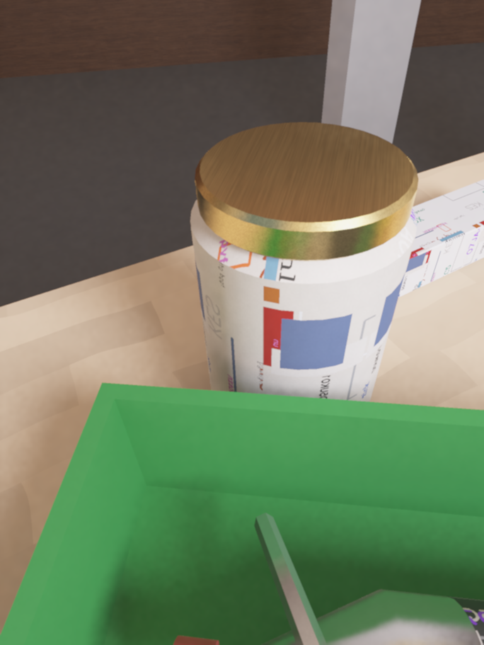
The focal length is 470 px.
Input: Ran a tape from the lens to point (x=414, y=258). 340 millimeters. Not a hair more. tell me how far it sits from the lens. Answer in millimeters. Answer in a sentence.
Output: Along the camera's viewing axis, point (x=414, y=258) is 340 millimeters out.
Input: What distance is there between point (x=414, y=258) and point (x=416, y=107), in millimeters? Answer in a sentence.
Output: Measured in 3D, the distance from point (x=414, y=258) to point (x=416, y=107) is 2998 millimeters.
